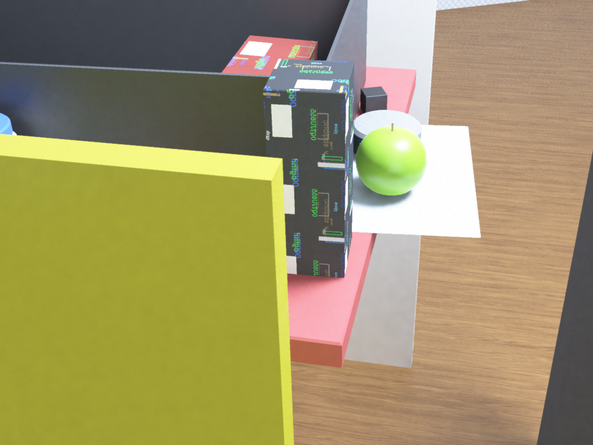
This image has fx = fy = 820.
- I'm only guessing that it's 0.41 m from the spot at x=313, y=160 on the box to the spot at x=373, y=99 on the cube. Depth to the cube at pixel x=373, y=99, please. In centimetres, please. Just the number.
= 107
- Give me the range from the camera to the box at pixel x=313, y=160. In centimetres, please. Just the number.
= 72.1
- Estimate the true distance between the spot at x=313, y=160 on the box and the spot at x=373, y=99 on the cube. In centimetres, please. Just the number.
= 37.4
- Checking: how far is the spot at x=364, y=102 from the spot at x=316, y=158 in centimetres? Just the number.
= 38.1
